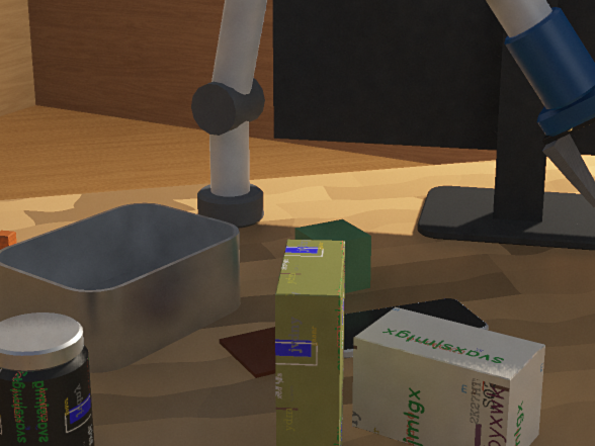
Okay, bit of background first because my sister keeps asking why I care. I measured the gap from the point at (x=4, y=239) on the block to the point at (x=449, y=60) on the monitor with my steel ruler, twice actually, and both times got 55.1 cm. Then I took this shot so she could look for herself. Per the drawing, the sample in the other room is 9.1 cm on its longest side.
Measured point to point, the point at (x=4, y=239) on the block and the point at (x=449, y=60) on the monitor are 55.1 cm apart.
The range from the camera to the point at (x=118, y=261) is 118.5 cm.
